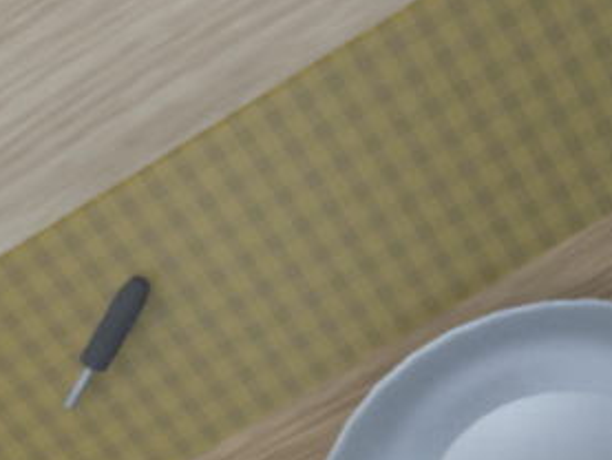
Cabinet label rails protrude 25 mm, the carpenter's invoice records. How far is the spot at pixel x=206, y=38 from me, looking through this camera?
927 mm from the camera.
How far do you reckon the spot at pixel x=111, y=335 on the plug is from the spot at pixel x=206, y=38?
About 695 mm.
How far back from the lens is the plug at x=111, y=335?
Maybe 277 mm.
